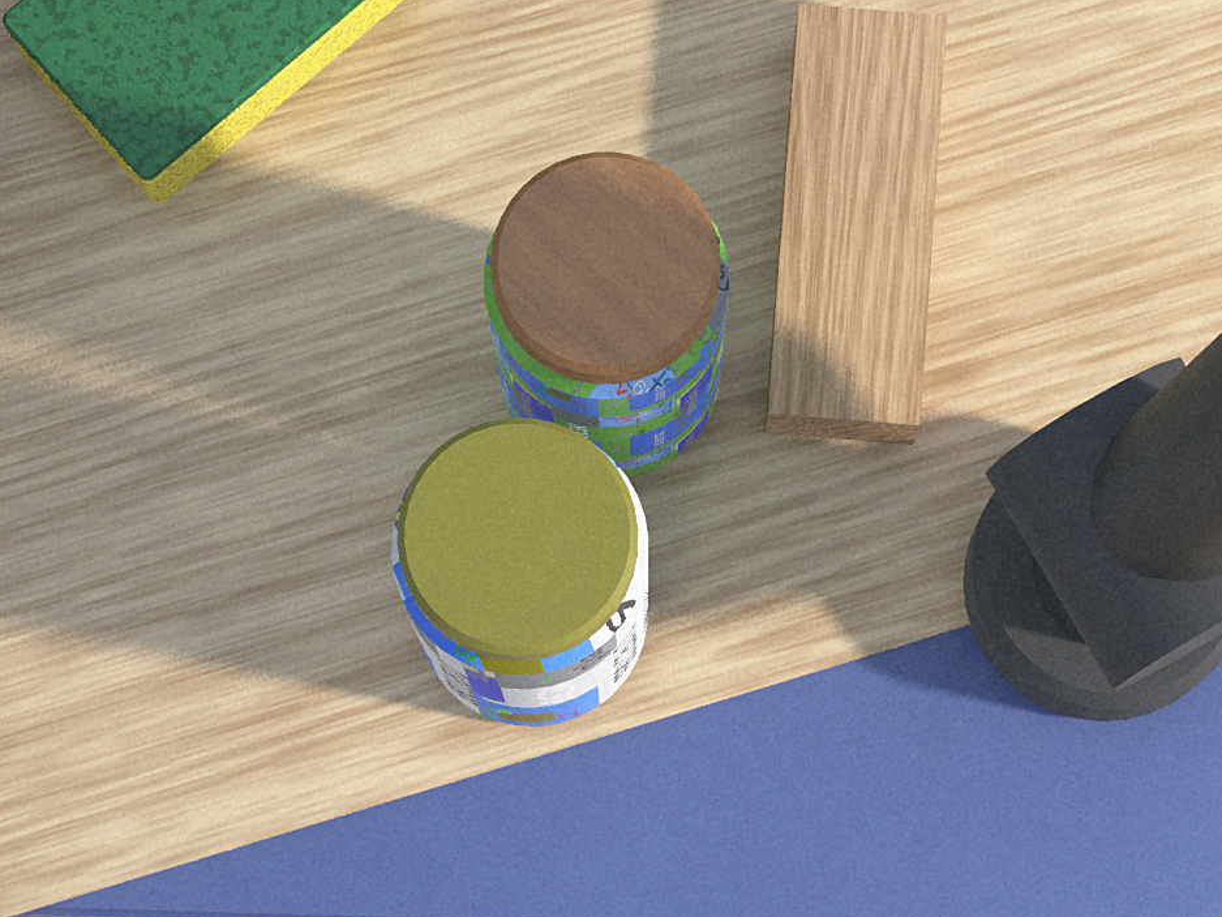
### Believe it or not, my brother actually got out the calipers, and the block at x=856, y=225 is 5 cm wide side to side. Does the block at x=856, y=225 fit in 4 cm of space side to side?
no

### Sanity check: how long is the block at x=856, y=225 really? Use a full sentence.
The longest visible dimension of the block at x=856, y=225 is 15 cm.

